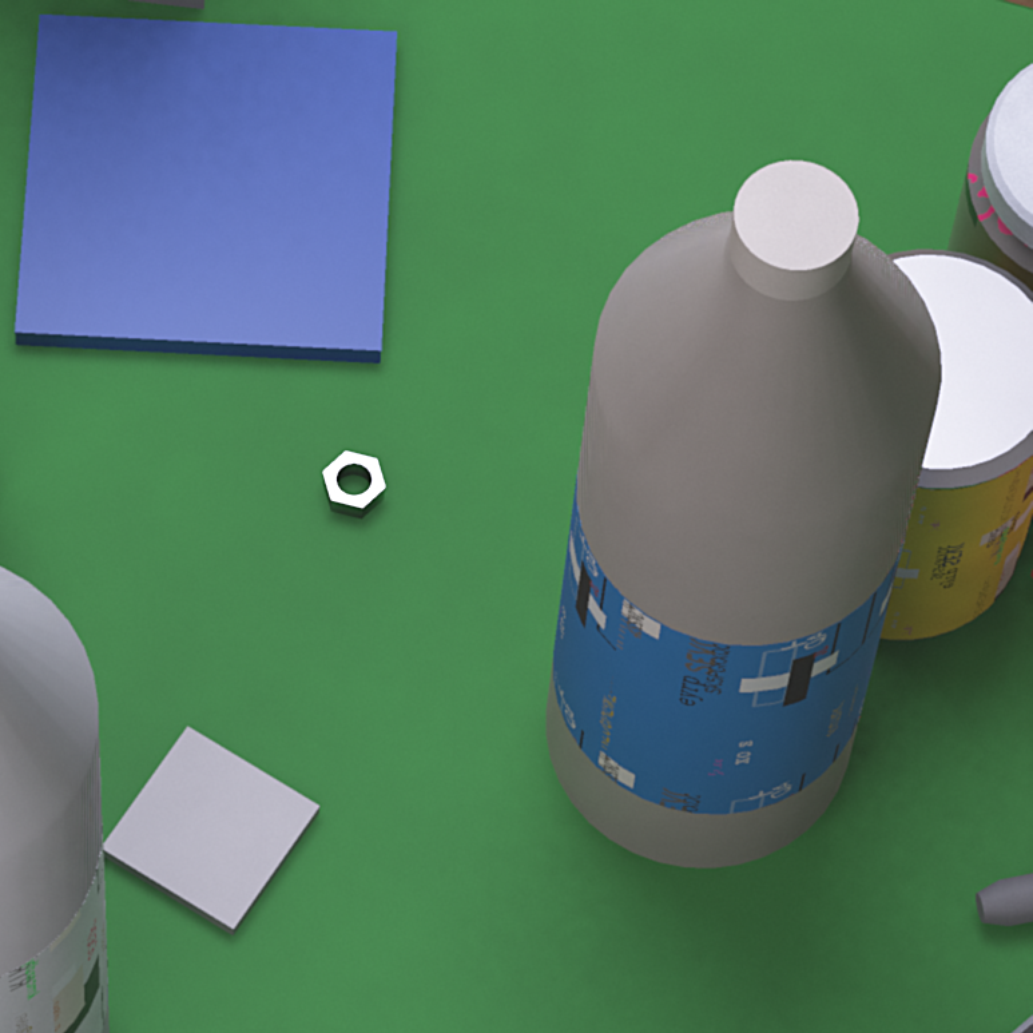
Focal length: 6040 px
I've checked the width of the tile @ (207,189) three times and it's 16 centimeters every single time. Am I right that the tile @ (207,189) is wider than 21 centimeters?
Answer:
no
